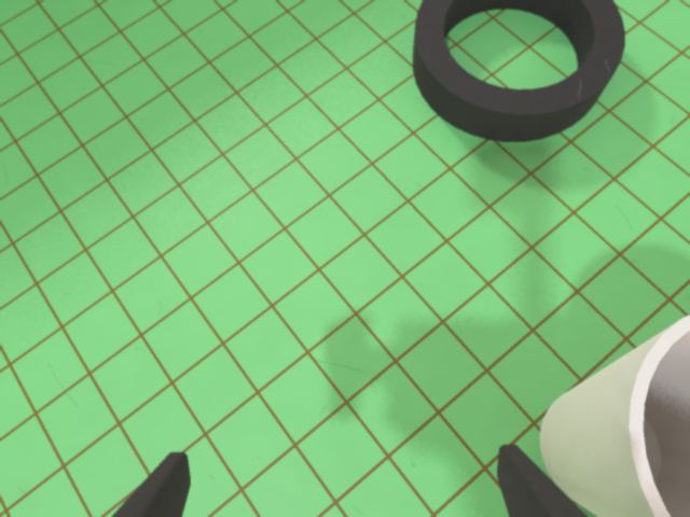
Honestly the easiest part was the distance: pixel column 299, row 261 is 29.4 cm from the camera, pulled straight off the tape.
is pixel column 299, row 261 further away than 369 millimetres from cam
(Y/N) N
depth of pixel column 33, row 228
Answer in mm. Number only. 314
